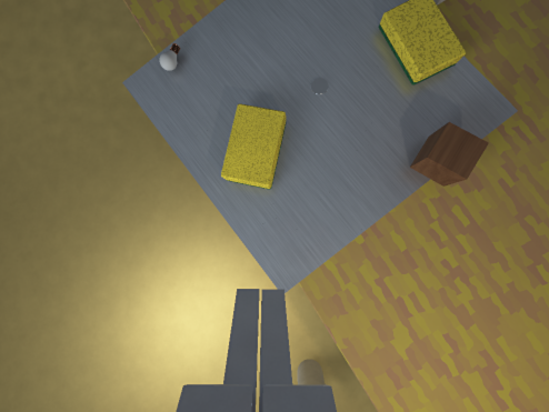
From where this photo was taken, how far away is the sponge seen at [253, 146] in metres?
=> That's 0.358 m.
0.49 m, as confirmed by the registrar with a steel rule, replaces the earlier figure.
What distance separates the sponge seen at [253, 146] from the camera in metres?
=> I'll go with the given 0.49 m.
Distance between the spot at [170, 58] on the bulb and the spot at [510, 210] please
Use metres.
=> Straight line: 0.689 m.
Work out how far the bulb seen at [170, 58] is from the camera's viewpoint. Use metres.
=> The camera is 0.531 m from the bulb seen at [170, 58].
